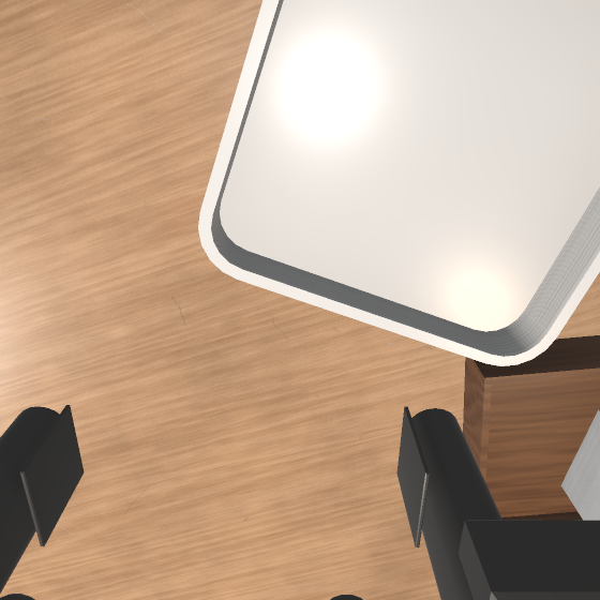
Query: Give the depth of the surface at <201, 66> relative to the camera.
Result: The camera sees the surface at <201, 66> at a depth of 21 cm.
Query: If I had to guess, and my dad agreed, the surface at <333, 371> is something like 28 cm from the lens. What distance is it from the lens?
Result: The depth at the surface at <333, 371> is 27 cm.
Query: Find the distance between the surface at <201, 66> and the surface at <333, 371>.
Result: As the crow flies, the surface at <201, 66> to the surface at <333, 371> is 16 cm.
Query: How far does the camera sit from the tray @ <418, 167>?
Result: The camera sees the tray @ <418, 167> at a depth of 23 cm.
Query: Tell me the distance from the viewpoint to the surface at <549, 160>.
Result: The surface at <549, 160> is at a depth of 22 cm.
